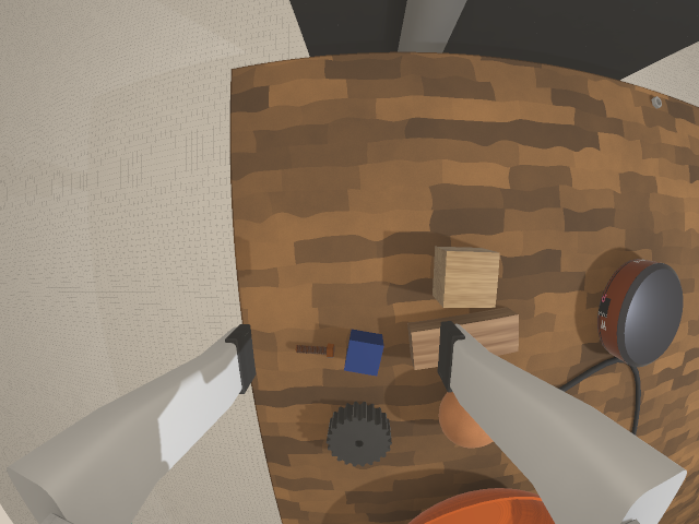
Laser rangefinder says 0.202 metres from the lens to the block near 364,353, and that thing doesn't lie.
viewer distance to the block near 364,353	0.202 metres
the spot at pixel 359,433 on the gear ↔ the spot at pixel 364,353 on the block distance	0.062 metres
